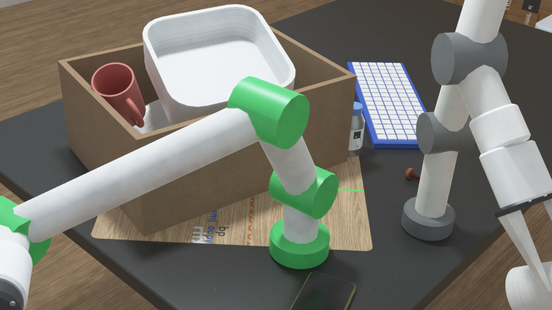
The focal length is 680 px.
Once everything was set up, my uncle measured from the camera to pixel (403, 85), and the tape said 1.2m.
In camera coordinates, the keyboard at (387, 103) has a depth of 1.139m.
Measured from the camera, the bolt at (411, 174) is 0.969m away.
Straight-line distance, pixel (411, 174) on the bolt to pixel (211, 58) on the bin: 0.331m.
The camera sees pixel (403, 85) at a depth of 1.2m.
